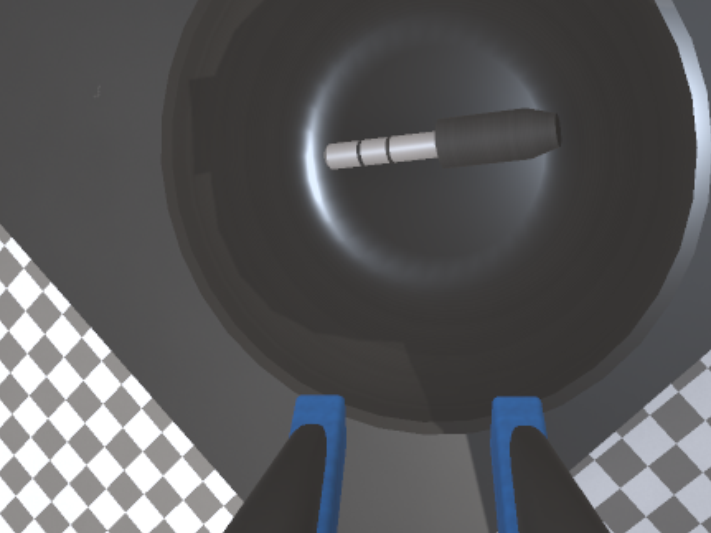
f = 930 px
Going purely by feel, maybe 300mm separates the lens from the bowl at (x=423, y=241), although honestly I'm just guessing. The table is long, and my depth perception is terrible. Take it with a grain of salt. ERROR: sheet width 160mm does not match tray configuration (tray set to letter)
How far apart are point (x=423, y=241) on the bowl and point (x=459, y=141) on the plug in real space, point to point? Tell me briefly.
Close to 31mm.

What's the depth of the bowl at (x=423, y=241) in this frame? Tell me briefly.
Maybe 234mm.

